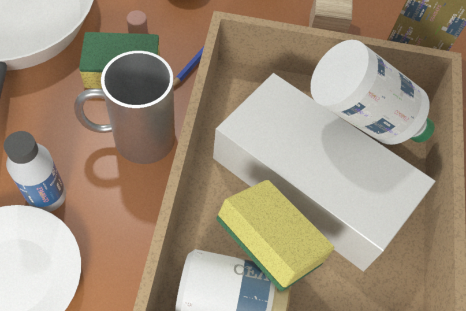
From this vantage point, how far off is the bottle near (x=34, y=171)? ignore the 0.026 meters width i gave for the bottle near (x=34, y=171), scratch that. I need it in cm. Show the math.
True size ≈ 4.3 cm
Opposite edges: (13, 181), (53, 161)
Size in pixels = sqrt((53 - 13)^2 + (181 - 161)^2) = 45 px
Focal length ≈ 520 px
Distance = focal length * true size / size in pixels = 520 * 4.3 / 45 = 49.7 cm
